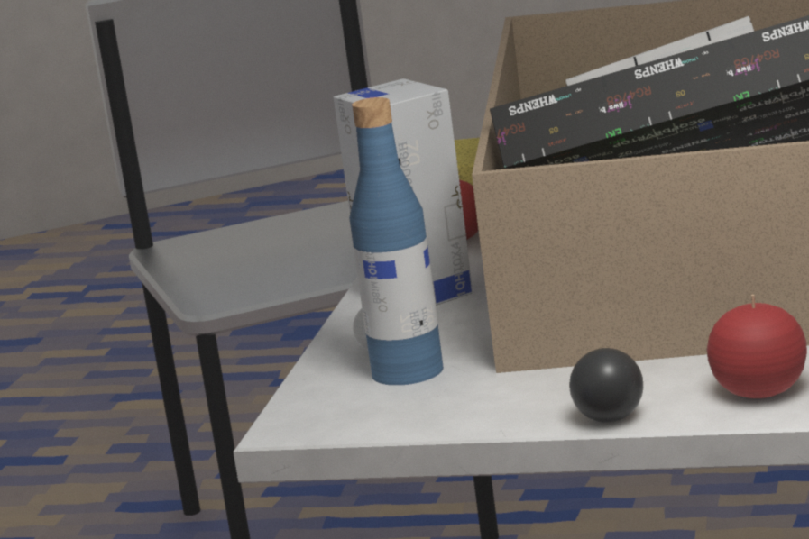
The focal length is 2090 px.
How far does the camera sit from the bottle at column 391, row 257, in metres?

1.67 m

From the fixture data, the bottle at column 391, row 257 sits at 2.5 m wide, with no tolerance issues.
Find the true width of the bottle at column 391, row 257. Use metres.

About 0.06 m, going by the photo. Is 2.5 m a typo?

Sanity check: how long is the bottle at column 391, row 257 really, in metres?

0.24 m

